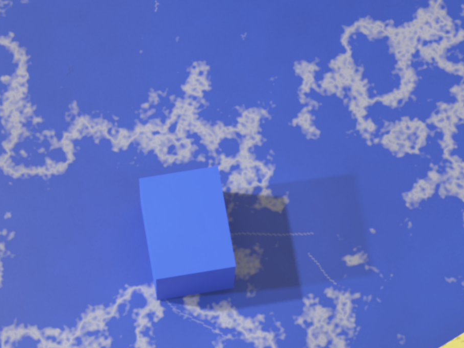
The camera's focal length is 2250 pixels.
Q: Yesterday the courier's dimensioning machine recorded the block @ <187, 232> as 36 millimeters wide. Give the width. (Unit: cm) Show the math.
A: True size: about 3.6 cm (from the question)
So the width is 3.6 cm.
